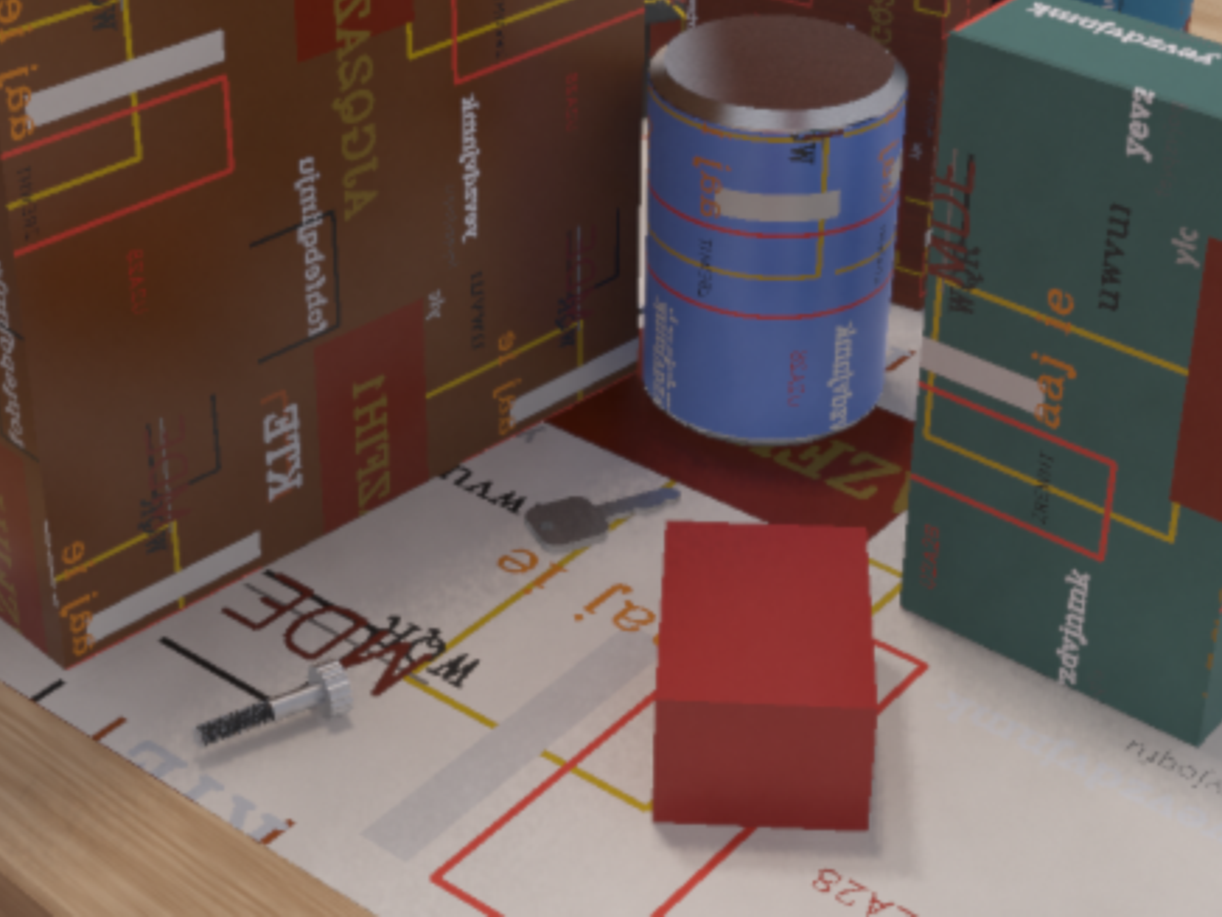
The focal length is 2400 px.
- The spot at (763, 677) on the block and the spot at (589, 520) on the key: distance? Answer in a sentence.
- A string stretched from the spot at (763, 677) on the block to the spot at (589, 520) on the key would measure 4.8 inches.
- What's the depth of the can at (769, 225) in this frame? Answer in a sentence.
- The can at (769, 225) is at a depth of 26.4 inches.
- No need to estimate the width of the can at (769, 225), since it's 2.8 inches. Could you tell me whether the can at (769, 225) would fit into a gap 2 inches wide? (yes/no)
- No.
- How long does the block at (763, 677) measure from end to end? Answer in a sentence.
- The span of the block at (763, 677) along its longest direction is 3 inches.
